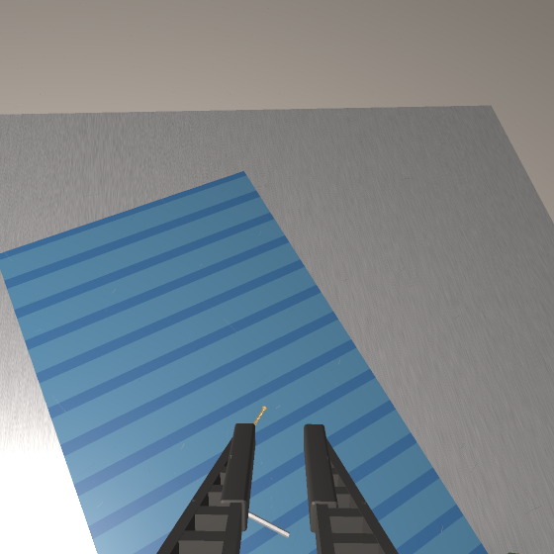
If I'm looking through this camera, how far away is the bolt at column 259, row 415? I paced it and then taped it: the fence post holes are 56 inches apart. Around 16 inches.
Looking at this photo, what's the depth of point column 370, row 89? Around 62 inches.
